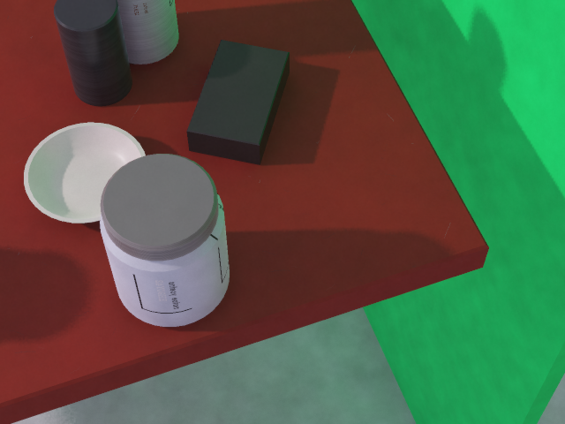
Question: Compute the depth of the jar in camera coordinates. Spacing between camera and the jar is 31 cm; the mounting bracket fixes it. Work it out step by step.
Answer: Distance ≈ 31.0 cm (from the question)
There's nothing to calculate: the depth is 31.0 cm.
